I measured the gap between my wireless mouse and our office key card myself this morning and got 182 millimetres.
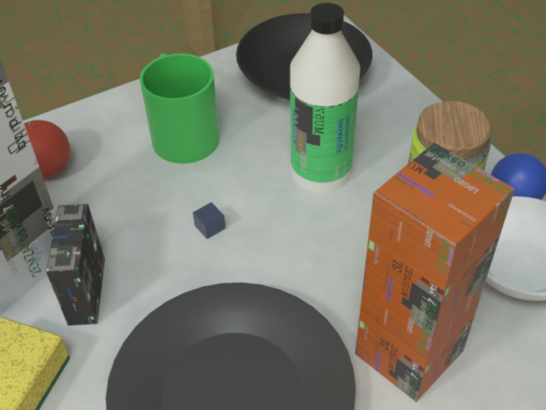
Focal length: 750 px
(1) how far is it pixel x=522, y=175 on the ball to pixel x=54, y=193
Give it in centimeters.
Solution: About 48 cm
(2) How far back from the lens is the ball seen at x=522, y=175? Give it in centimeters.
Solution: About 73.1 cm
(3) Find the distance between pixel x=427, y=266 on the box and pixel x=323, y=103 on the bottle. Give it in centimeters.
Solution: About 24.3 cm
